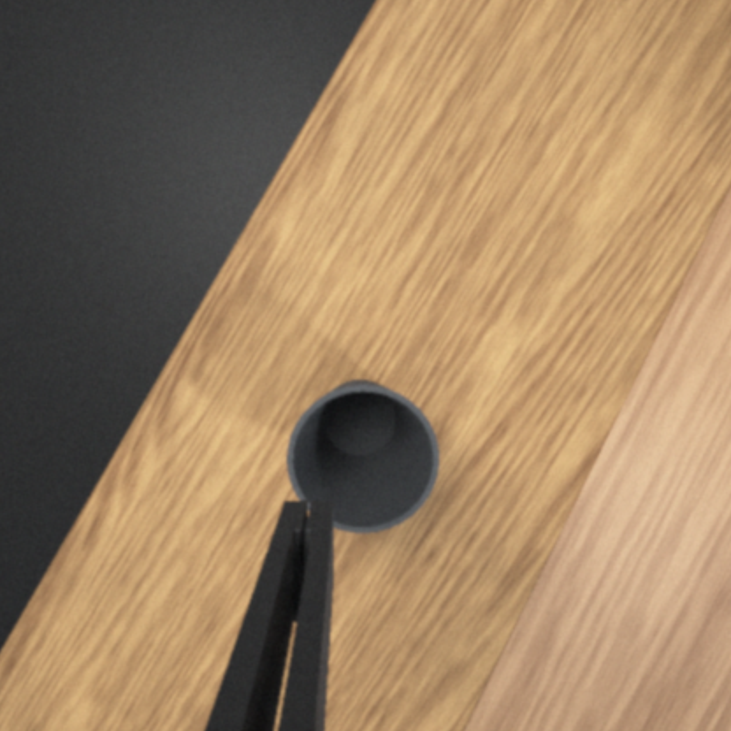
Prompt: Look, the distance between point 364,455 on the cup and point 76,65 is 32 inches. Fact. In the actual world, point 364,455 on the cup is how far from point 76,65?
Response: 32 inches

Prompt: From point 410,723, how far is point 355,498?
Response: 5.5 inches

